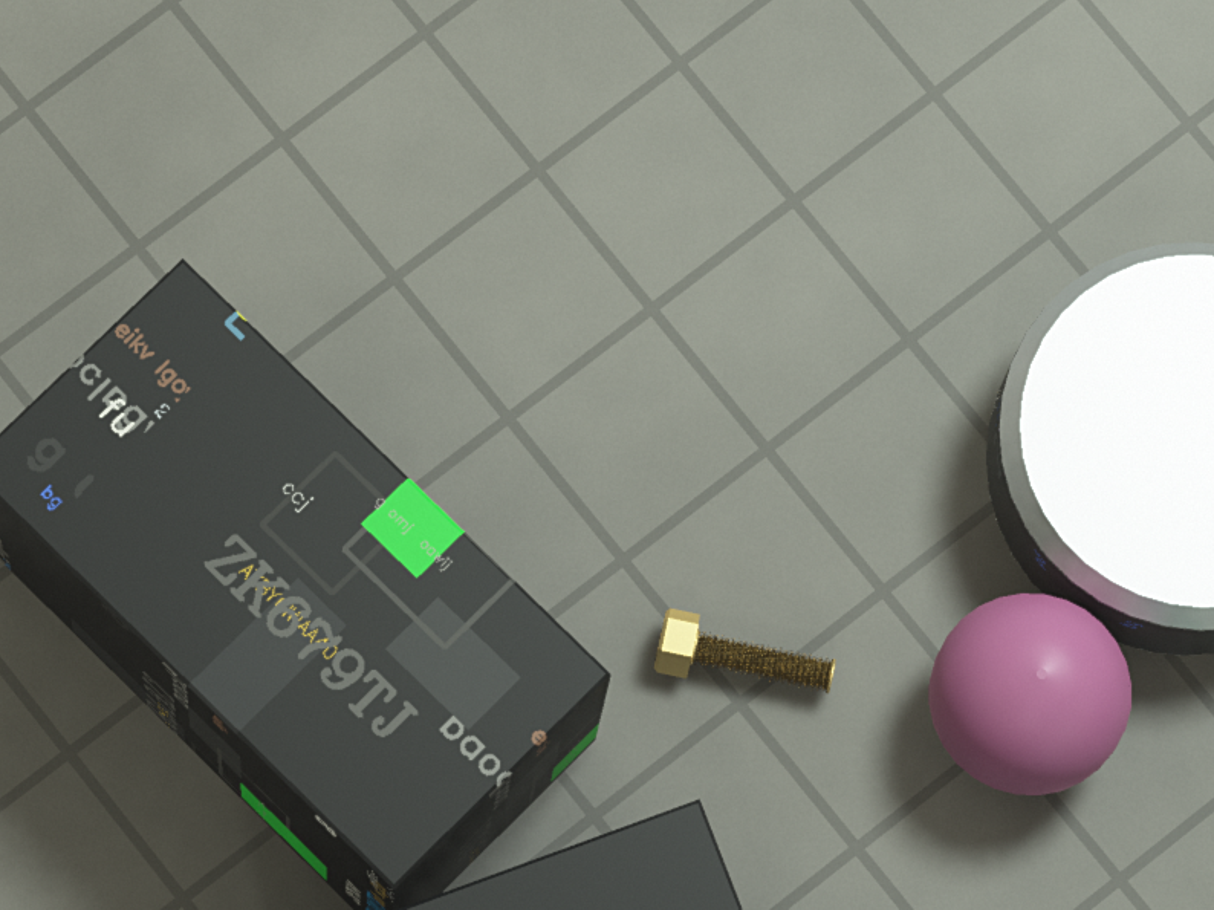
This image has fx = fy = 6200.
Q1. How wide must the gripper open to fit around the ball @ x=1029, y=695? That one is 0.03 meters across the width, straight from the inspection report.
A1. 0.03 meters

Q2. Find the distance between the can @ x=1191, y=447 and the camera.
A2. About 0.94 meters

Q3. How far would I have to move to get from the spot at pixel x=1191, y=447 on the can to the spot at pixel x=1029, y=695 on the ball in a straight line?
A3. About 0.05 meters

